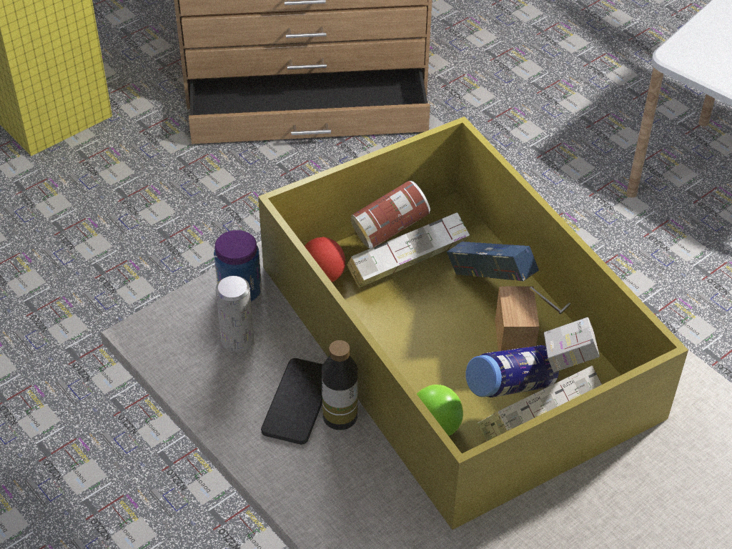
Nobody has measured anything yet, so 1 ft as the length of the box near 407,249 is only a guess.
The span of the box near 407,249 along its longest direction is 0.7 ft.
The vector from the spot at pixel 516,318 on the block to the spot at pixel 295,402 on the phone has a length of 1.2 ft.
